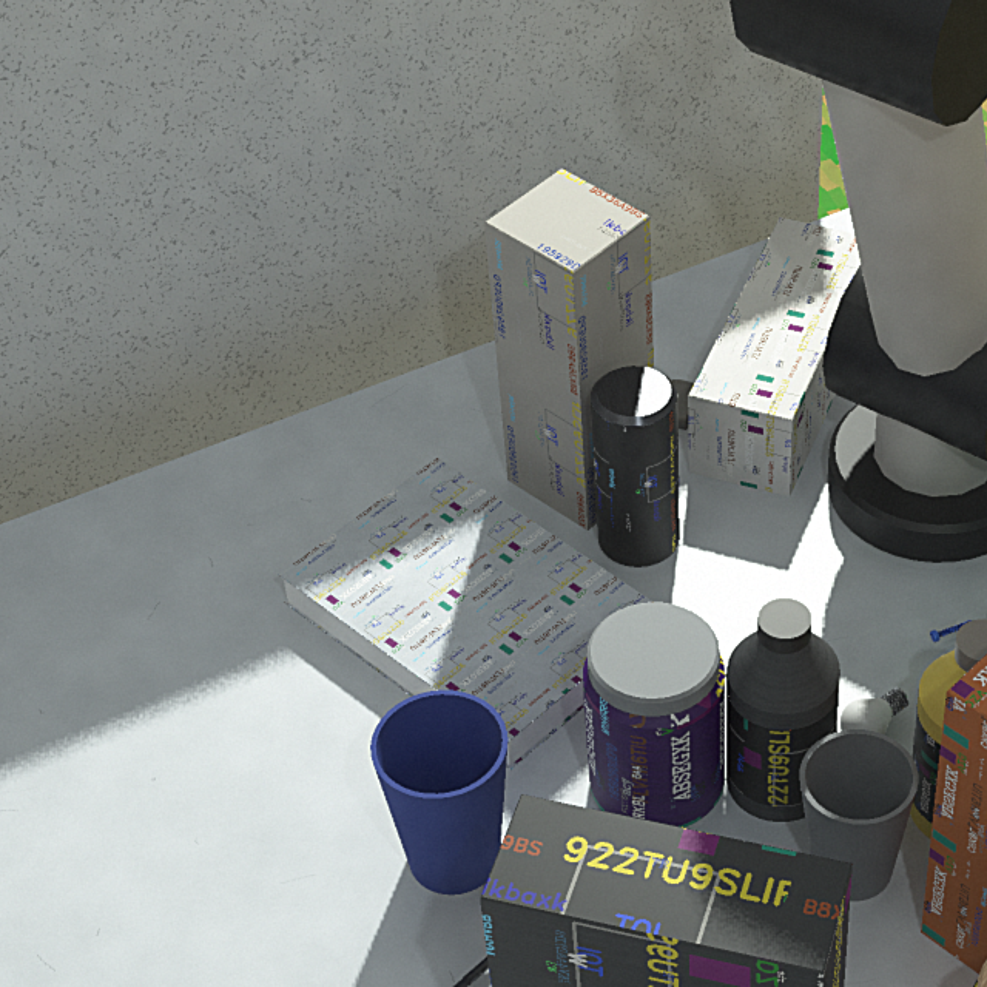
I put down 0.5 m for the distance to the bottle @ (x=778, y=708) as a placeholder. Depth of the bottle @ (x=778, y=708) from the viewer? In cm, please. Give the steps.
True size ≈ 6.2 cm
Edges: (727, 709), (838, 709)
Size in the image = 838 - 727 = 111 px
Focal length ≈ 2380 px
Distance from the camera = focal length · true size / size in the image = 2380 · 6.2 / 111 = 132.9 cm
